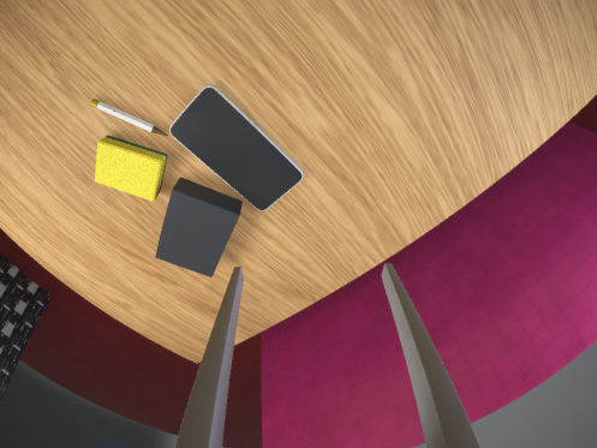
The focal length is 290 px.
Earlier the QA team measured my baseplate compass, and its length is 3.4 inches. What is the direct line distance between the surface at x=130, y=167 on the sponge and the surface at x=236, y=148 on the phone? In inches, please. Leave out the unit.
5.2
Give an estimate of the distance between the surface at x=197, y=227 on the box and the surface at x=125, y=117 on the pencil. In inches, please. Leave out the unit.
6.4
